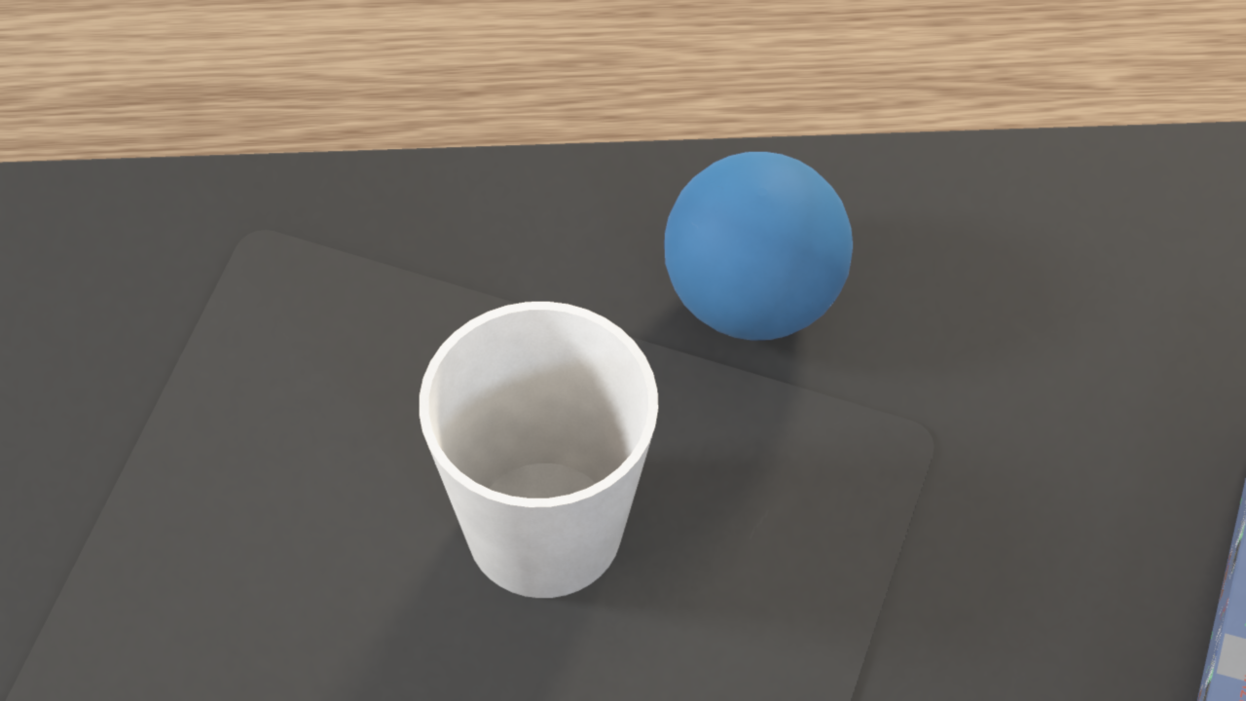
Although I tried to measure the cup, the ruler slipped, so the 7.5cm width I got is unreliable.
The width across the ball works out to 6.5cm.
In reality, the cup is 7.3cm wide.
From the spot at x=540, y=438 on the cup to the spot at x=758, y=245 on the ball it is 10cm.
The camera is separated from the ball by 95.6cm.
